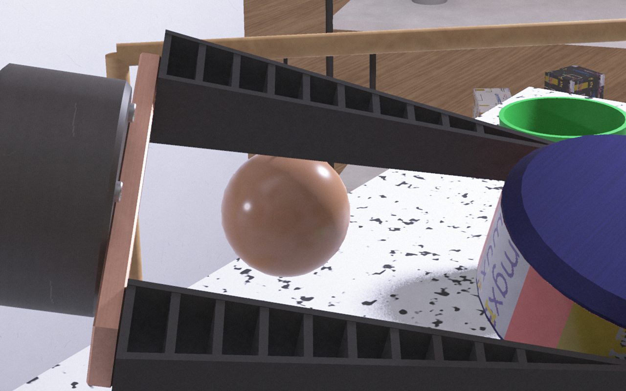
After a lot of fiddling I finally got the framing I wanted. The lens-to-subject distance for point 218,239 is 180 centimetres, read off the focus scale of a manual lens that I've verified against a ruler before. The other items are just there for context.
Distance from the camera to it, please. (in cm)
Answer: 180 centimetres
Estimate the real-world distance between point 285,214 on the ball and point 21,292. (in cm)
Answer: 30.8 centimetres
